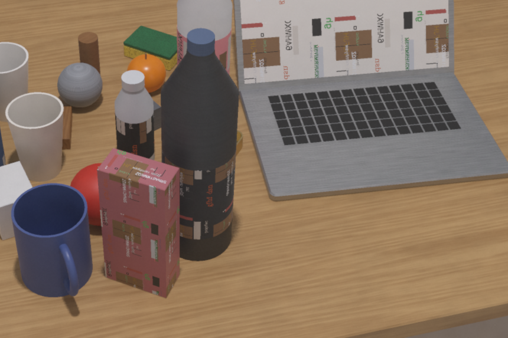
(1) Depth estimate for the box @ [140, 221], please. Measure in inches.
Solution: 39.8 inches
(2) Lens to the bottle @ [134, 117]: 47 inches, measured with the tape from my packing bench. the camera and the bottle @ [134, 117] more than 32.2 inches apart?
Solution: Yes
